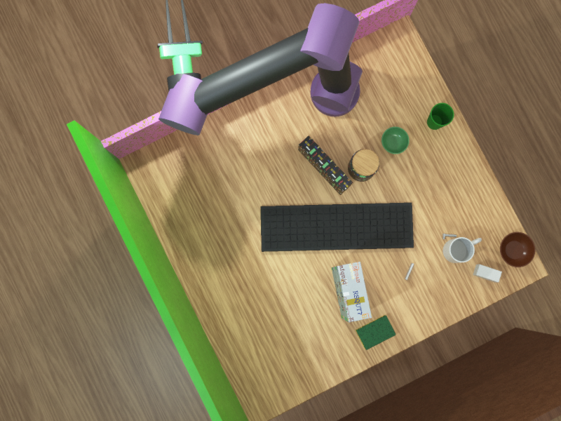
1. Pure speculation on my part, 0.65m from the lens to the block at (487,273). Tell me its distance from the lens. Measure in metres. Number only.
2.16
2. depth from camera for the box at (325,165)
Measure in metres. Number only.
2.13
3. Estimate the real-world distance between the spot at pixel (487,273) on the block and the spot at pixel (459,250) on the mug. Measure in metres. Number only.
0.1
